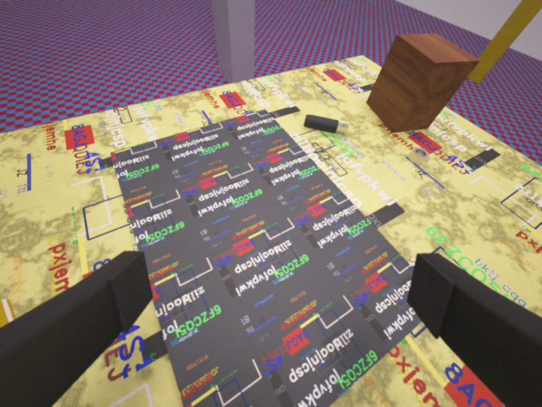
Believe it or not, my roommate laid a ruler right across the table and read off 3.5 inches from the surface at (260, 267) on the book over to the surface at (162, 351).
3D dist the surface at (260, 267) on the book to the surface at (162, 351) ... 3.5 inches
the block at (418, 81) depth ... 10.4 inches
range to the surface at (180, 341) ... 5.9 inches
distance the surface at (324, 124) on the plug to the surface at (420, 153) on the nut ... 5.1 inches
